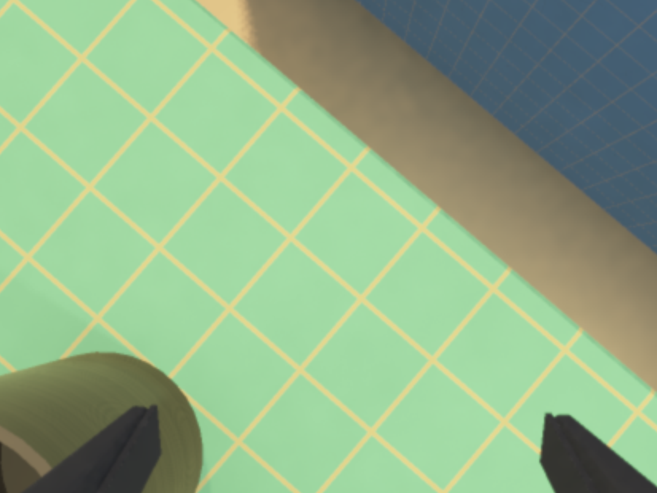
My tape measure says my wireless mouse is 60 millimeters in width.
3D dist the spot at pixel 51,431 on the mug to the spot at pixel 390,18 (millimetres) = 1015
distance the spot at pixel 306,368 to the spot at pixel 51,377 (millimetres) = 98
